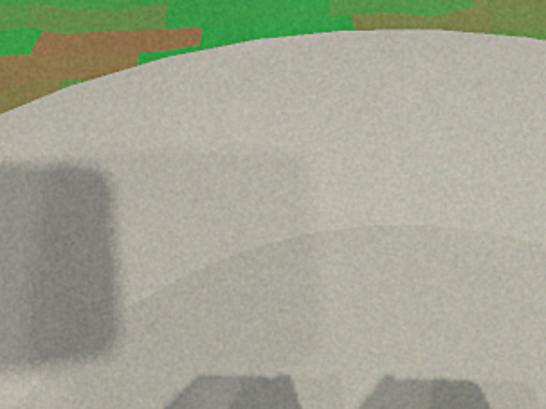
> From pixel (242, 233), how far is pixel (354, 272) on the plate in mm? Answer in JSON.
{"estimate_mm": 24}
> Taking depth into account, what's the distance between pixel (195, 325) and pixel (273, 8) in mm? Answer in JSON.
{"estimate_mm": 118}
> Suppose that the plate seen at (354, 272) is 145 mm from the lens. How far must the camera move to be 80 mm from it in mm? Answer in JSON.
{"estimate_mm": 65}
